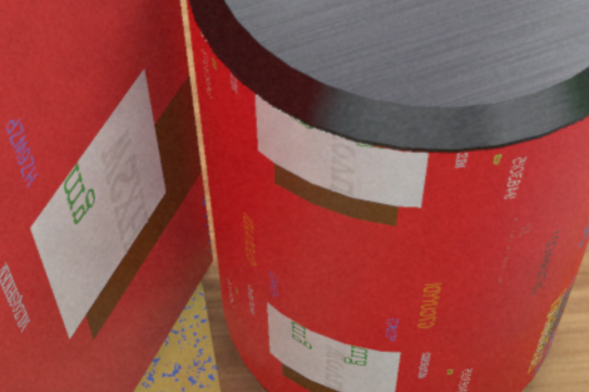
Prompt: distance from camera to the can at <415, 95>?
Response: 163 millimetres

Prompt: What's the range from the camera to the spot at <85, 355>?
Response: 224 millimetres

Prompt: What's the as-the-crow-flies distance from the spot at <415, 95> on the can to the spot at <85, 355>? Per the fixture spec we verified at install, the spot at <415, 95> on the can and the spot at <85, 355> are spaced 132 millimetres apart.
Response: 132 millimetres

